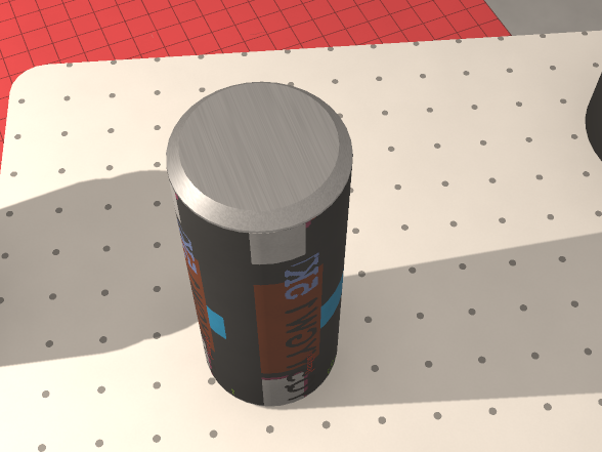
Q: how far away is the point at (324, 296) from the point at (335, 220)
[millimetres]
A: 41 mm
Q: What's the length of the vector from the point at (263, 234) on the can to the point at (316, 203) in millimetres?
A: 17 mm
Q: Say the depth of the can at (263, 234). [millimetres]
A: 244 mm
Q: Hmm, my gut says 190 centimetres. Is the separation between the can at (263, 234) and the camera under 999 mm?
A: yes
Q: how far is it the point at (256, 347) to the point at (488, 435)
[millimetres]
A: 104 mm
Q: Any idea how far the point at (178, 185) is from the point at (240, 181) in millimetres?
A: 17 mm
